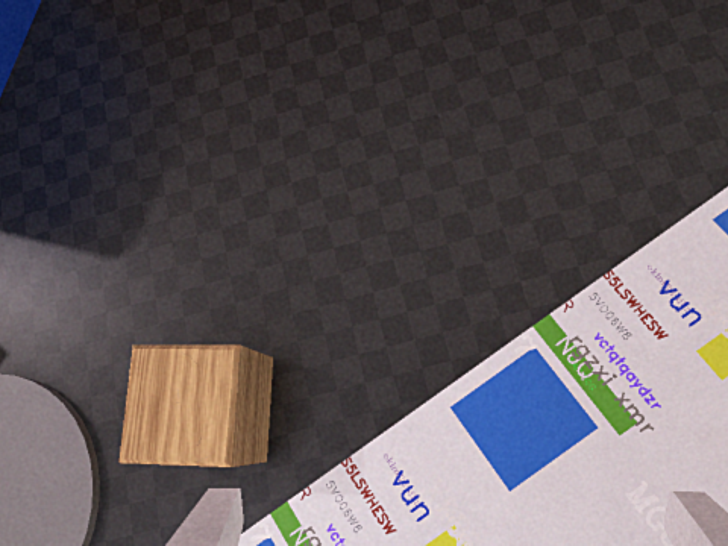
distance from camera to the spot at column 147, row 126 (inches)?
9.3 in
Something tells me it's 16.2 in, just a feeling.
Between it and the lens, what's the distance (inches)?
9.3 in
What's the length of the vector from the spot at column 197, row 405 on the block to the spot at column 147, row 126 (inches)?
4.7 in
